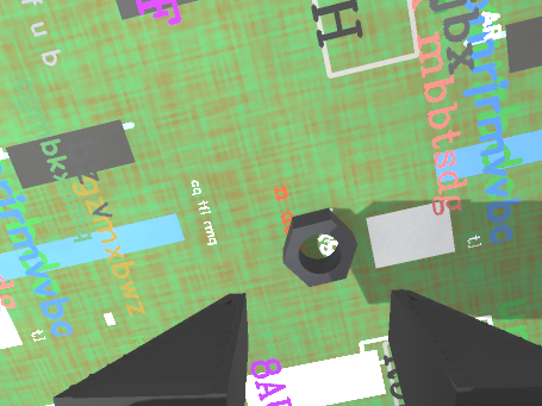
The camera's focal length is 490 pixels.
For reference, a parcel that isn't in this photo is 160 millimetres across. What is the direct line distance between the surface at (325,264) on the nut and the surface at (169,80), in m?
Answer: 0.094 meters
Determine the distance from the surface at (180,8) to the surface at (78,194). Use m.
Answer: 0.083 meters
